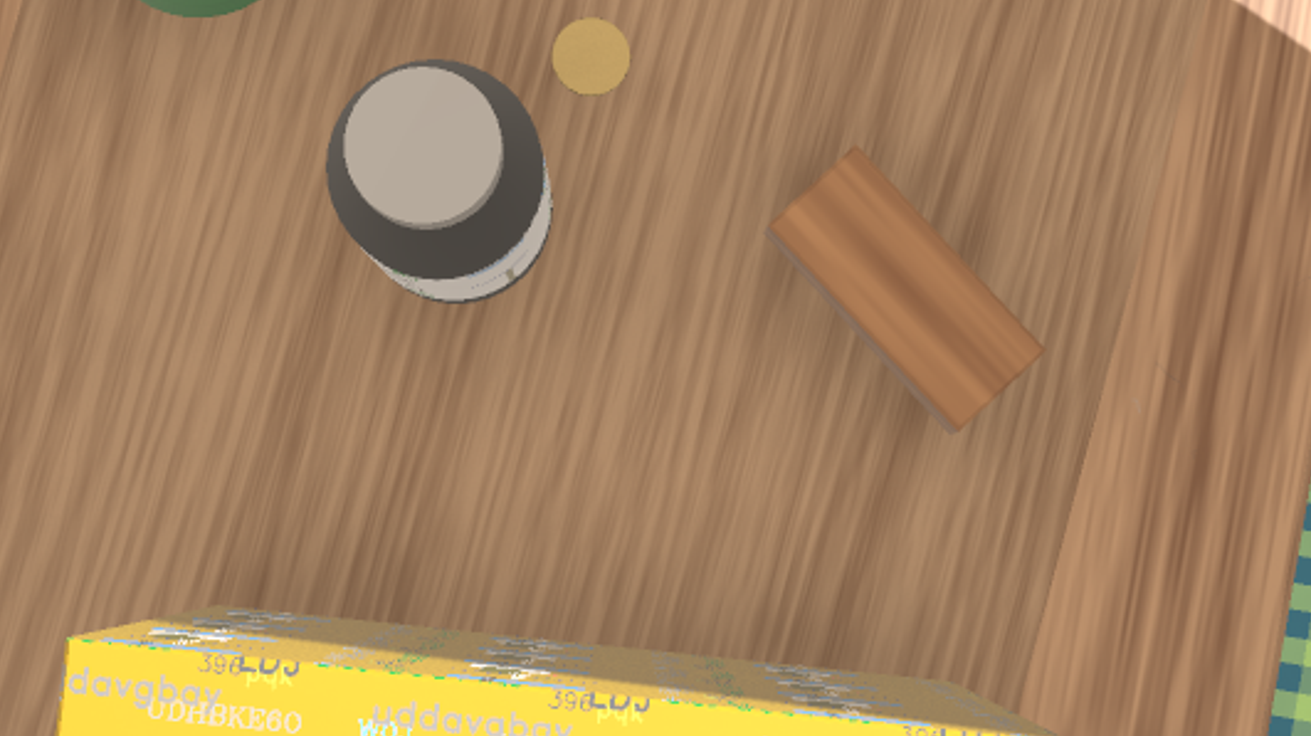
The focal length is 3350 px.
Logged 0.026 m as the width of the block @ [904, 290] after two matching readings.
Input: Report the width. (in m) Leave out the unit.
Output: 0.026
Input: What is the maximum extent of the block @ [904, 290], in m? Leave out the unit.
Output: 0.056
